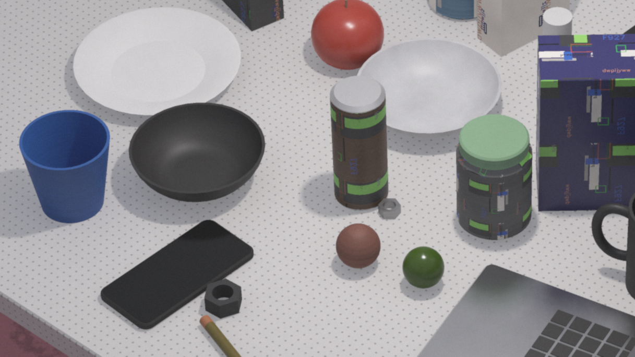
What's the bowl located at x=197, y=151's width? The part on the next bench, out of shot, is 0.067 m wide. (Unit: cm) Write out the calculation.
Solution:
Distance from the camera ≈ 281.3 cm
Edge pixels: (129, 152), (264, 152)
Size in the image = 264 − 129 = 135 px
Focal length ≈ 2870 px
True size = distance from the camera × size in the image / focal length = 281.3 × 135 / 2870 = 13.2 cm
